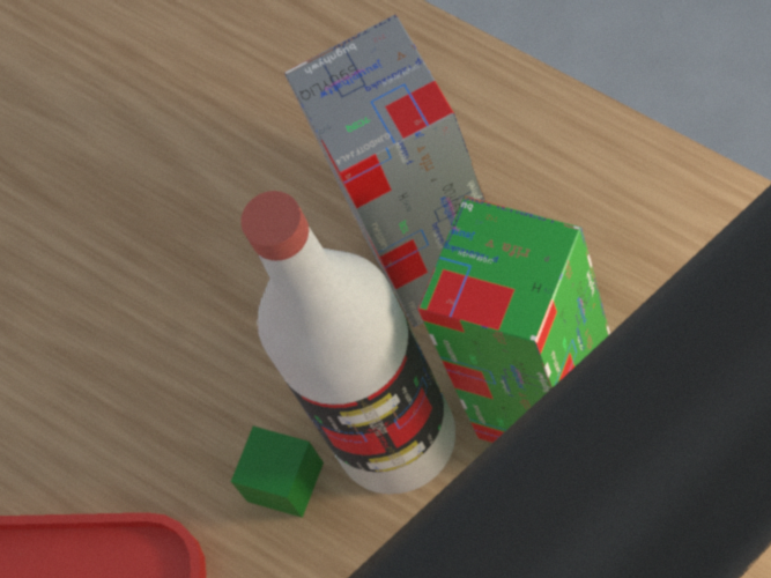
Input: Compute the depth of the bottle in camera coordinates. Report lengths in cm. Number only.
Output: 110.2
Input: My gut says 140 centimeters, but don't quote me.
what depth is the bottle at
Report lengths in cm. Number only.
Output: 110.2
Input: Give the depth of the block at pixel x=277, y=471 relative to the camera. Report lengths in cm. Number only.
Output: 125.9
